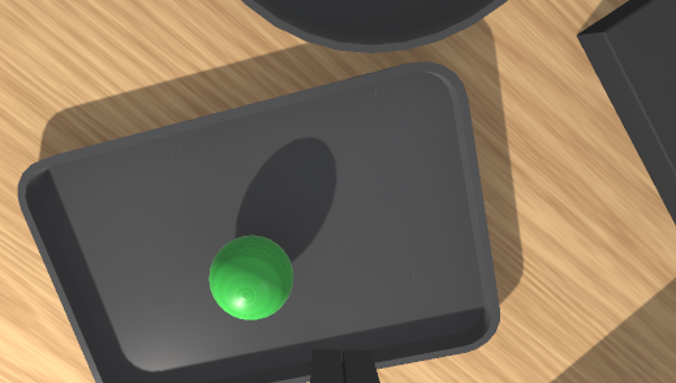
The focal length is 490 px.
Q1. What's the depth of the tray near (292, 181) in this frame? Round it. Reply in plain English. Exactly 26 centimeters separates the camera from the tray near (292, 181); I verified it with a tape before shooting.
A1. That's 26 centimeters.

